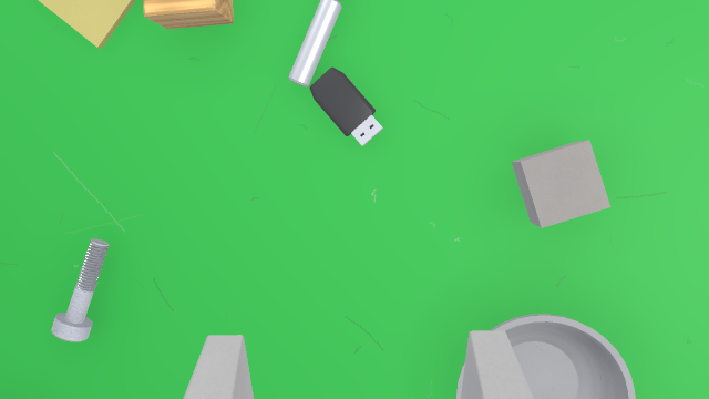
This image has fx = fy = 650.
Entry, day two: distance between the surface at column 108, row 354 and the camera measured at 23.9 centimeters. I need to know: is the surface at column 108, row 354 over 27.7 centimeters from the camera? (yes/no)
No
